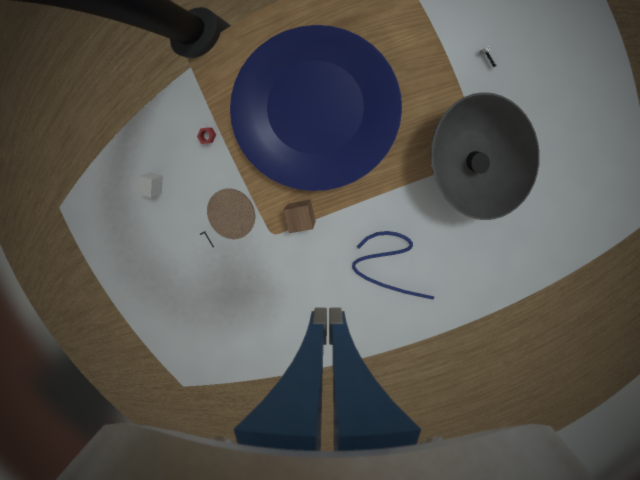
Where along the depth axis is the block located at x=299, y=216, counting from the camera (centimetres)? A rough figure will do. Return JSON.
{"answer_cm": 39}
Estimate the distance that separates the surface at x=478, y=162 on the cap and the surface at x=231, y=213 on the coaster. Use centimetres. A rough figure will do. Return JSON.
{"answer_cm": 40}
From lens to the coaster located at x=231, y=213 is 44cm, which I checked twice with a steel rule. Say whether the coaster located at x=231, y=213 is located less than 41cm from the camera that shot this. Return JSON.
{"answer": false}
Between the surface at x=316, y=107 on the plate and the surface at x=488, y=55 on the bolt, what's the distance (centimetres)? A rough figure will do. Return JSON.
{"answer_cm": 28}
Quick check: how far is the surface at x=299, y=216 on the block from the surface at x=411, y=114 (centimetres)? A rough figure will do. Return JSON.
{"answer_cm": 23}
